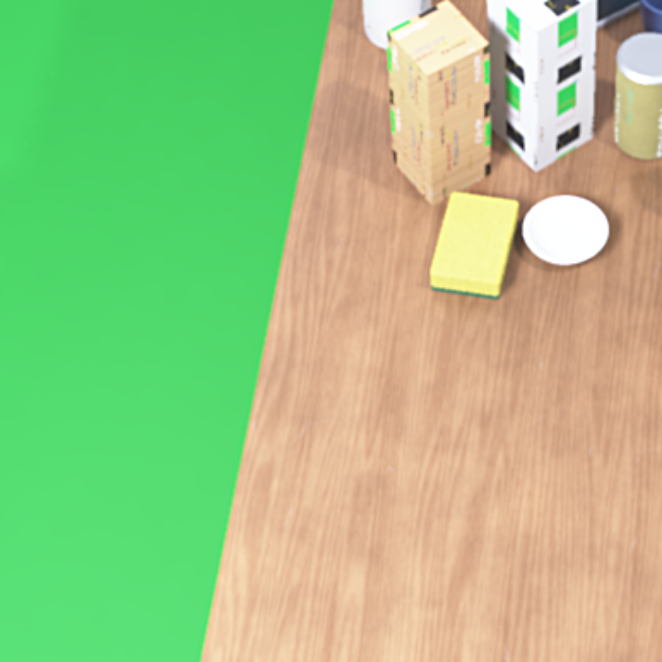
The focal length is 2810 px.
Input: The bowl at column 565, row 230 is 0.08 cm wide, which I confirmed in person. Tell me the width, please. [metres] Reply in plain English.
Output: It looks closer to 0.08 m, so I'd double-check that 0.08 cm.
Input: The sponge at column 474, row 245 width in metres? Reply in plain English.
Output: Roughly 0.07 m.
